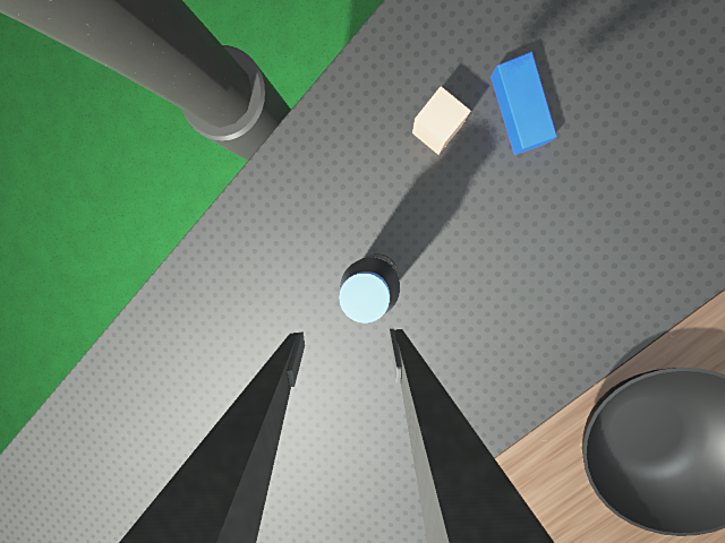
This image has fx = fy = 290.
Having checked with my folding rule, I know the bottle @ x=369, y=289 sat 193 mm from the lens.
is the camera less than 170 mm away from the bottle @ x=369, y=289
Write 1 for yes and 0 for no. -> 0
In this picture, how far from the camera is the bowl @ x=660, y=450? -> approximately 320 mm
